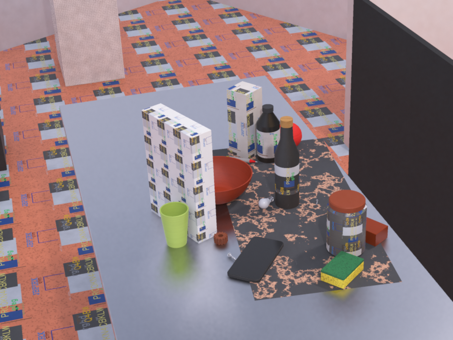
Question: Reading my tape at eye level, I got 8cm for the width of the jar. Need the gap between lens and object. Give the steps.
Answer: Actual size ~ 8.0 cm, as given
Opposite edges: (327, 222), (366, 223)
Size in the image = sqrt((366 - 327)**2 + (223 - 222)**2) = 39 px
Focal length ~ 850 px
Distance = focal length * actual size / size in the image = 850 * 8.0 / 39 = 174.4 cm
